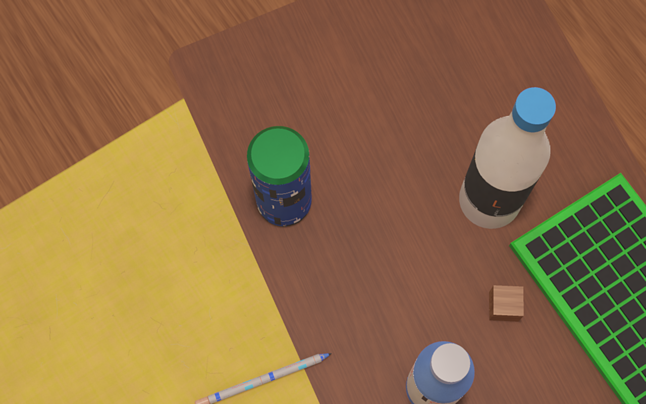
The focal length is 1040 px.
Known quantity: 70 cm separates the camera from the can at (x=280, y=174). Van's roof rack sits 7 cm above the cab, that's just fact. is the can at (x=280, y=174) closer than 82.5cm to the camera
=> yep
